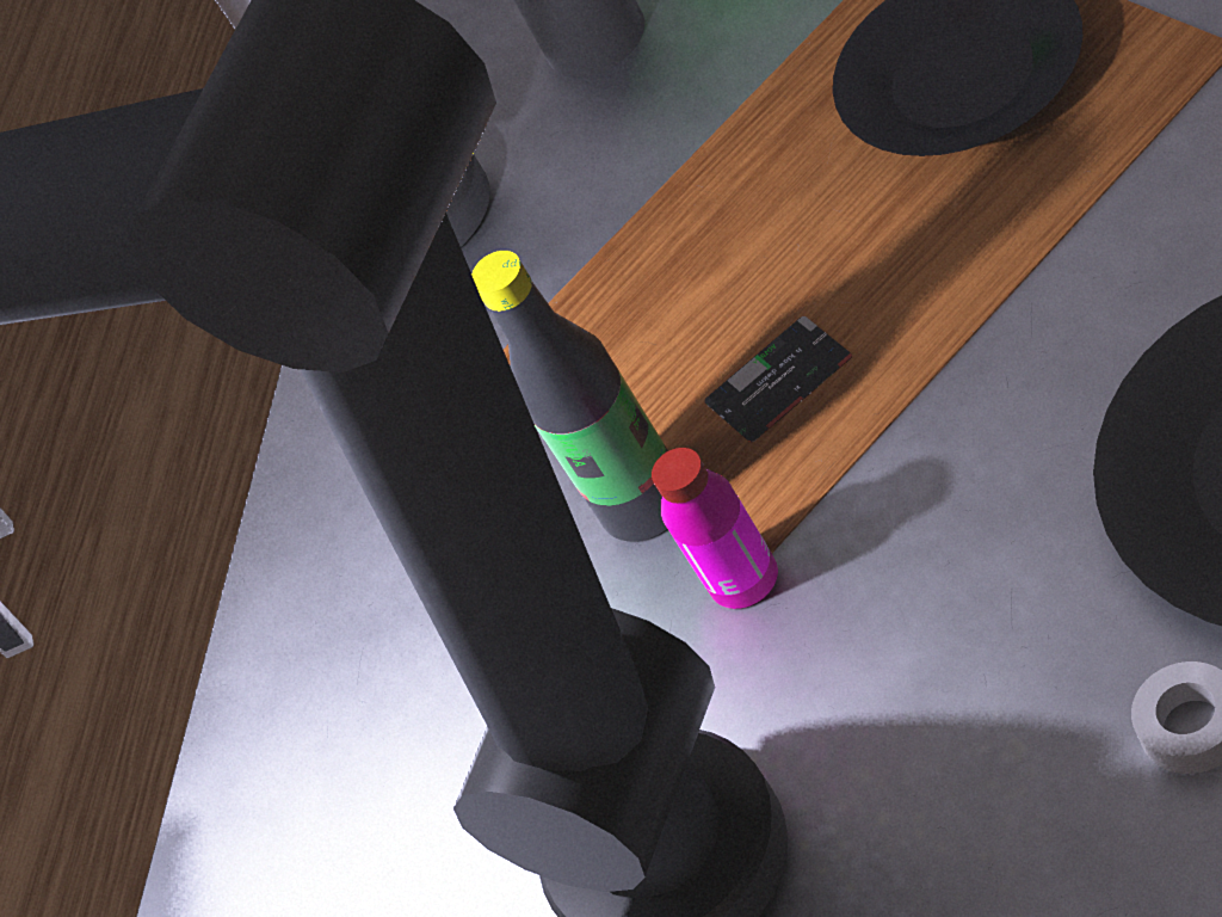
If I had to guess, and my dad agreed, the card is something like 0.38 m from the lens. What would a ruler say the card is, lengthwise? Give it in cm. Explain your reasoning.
Distance ≈ 173.0 cm
Edge pixels: (727, 422), (827, 336)
Apparent size = √((827 - 727)² + (422 - 336)²) = 132 px
Focal length ≈ 2740 px
Real size = distance · apparent size / focal length = 173.0 · 132 / 2740 = 8.3 cm
